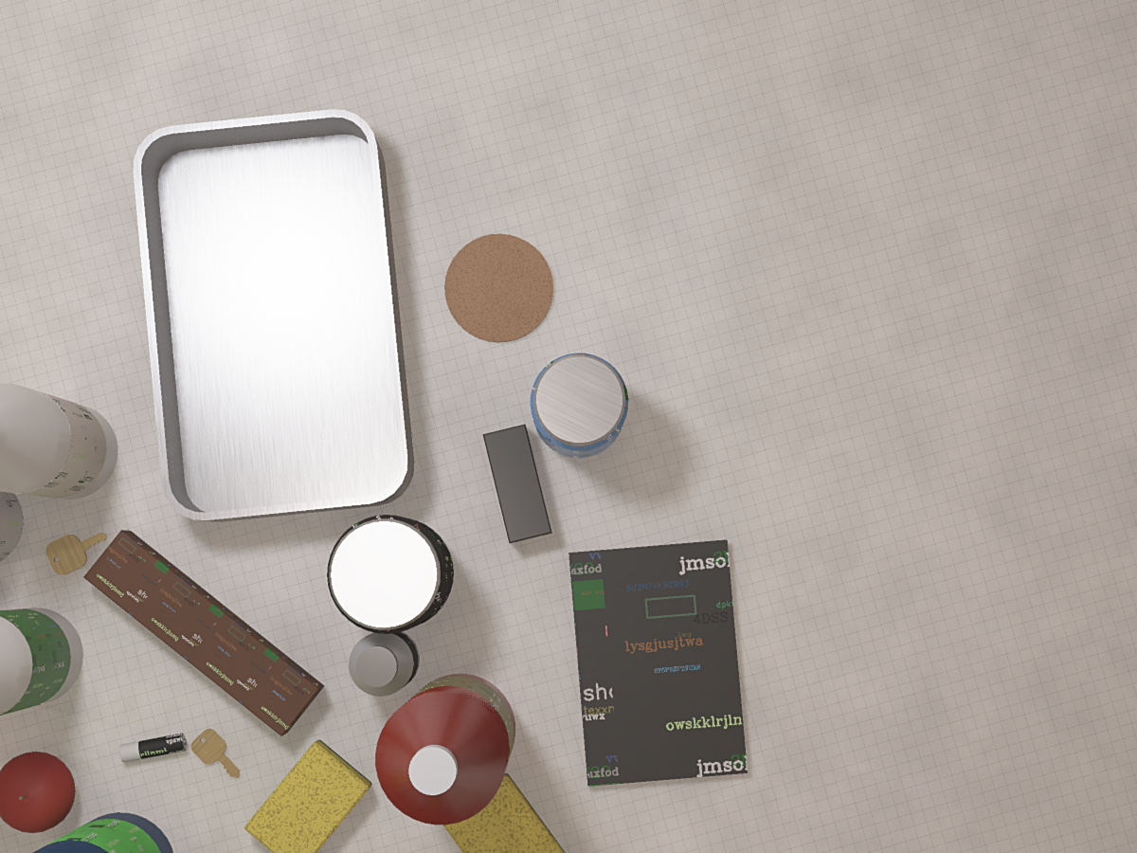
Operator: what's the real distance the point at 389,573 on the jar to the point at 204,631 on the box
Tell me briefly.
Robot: ~0.18 m
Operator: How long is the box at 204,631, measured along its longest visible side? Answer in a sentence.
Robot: It's about 0.2 m long.
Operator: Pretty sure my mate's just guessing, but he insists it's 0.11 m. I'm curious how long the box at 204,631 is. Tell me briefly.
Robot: Looks like 0.2 m.
